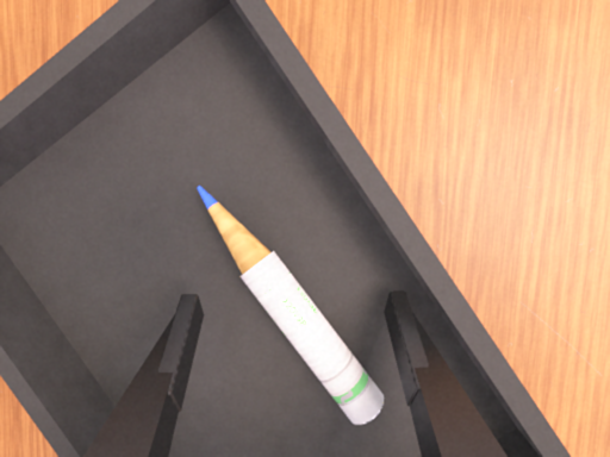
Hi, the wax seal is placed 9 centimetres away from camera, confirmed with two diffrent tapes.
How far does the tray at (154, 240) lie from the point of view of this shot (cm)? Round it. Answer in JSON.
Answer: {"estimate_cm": 14}
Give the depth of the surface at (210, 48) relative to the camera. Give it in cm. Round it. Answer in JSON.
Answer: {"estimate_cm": 14}
